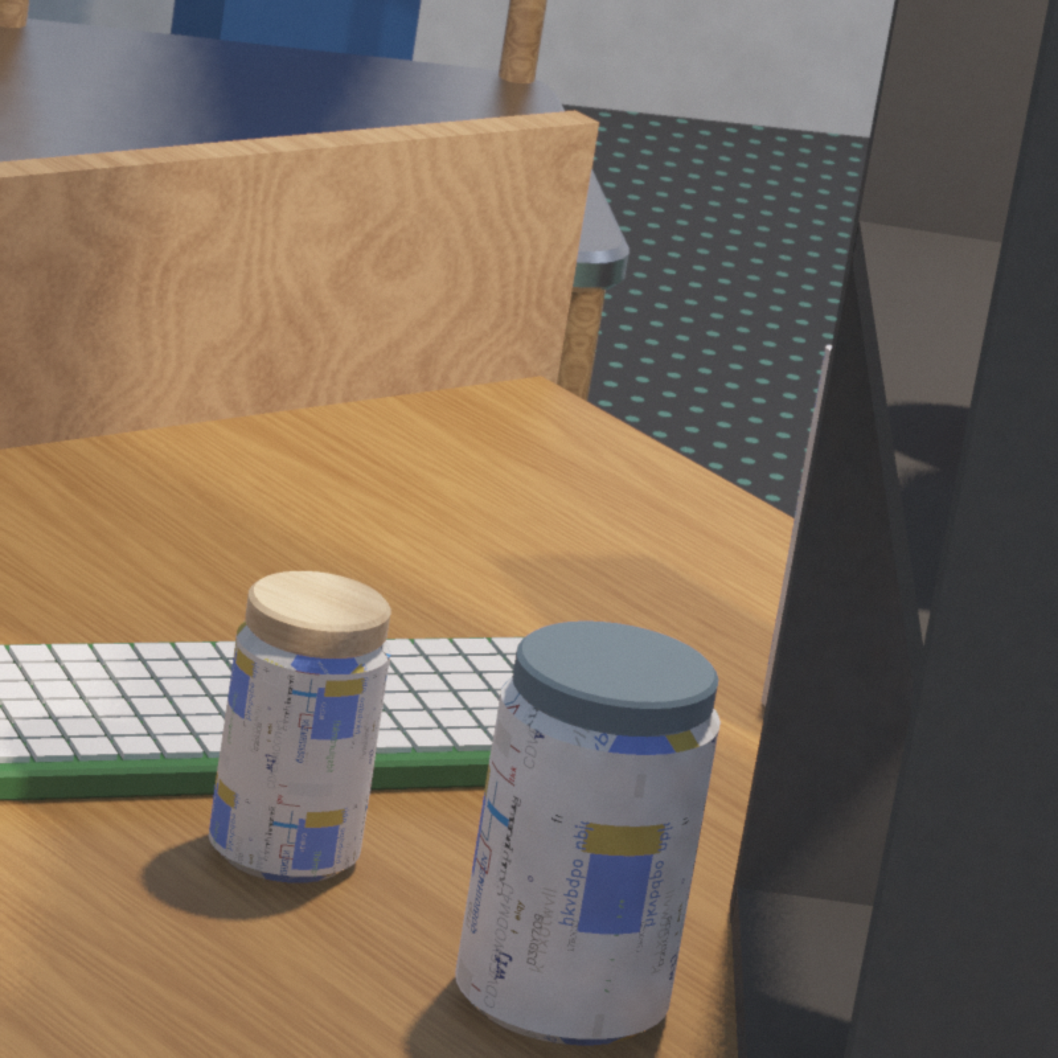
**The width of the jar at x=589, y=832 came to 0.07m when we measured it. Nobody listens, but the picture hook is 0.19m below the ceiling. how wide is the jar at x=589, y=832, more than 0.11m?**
no

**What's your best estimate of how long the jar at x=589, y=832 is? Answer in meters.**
0.14m

